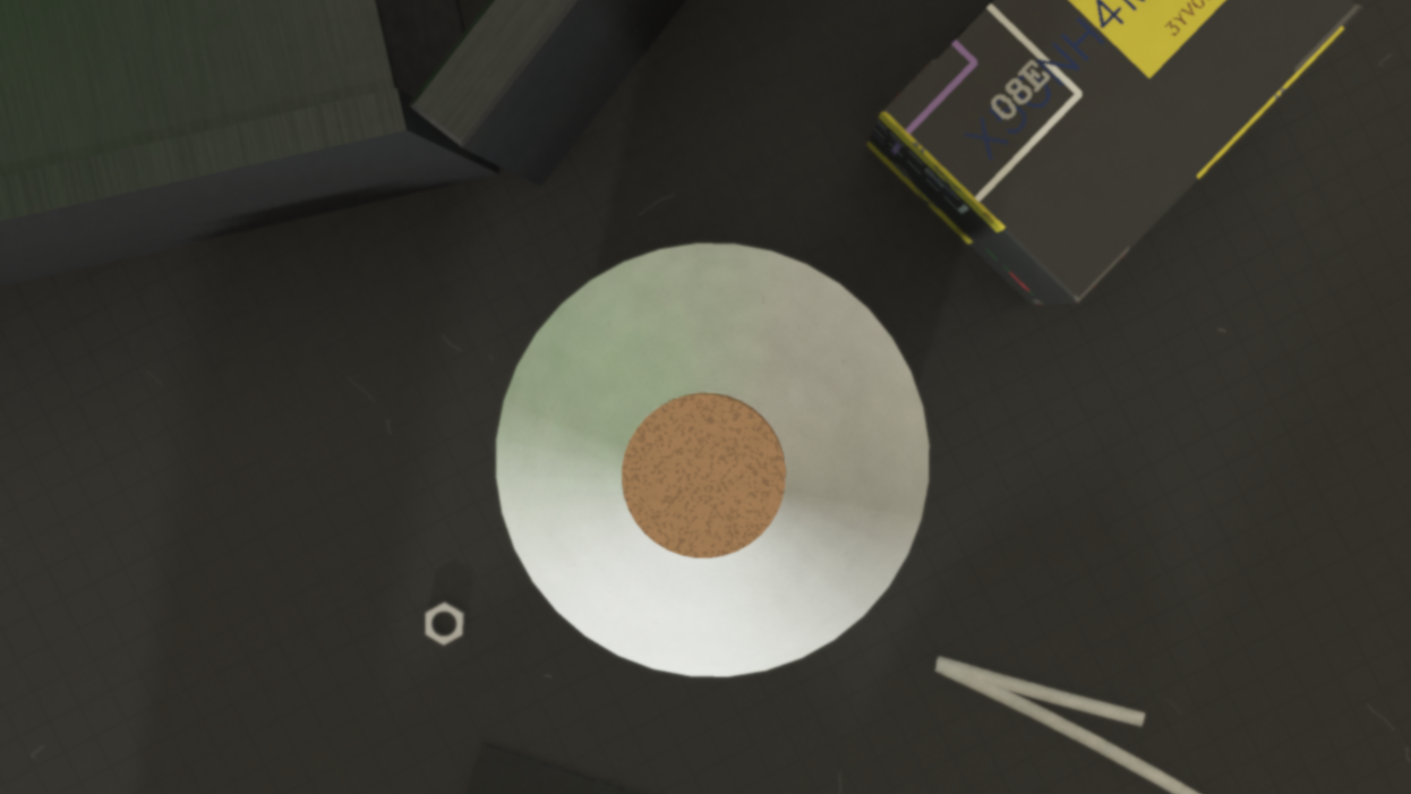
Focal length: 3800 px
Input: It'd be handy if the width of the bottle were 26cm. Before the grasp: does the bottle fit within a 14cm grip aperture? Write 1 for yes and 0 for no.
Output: 1
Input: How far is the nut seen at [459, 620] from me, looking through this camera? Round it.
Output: approximately 100cm
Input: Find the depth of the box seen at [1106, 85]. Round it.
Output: approximately 84cm
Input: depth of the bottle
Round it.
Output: approximately 69cm
